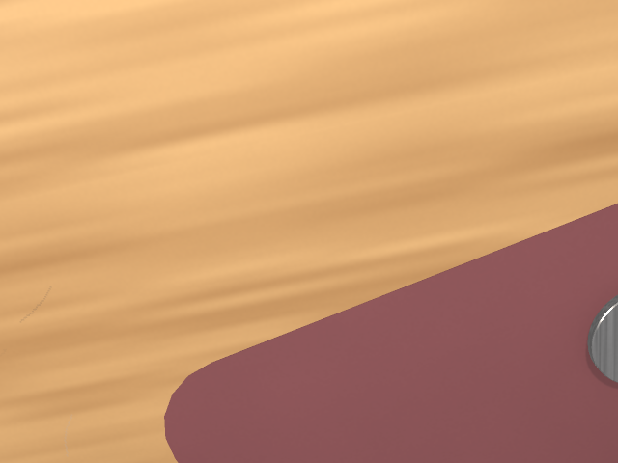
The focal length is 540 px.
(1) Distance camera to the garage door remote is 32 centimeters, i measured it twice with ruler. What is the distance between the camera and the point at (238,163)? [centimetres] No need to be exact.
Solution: Roughly 9 centimeters from the viewpoint.
